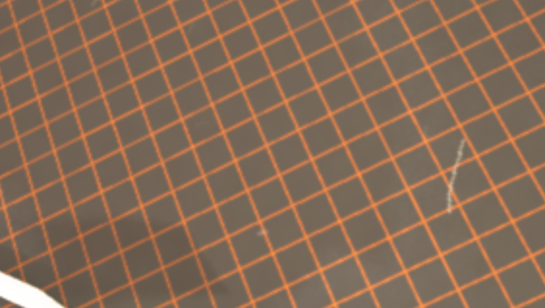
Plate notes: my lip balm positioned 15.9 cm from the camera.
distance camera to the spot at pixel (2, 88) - 20.3 cm
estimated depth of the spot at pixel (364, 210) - 16 cm
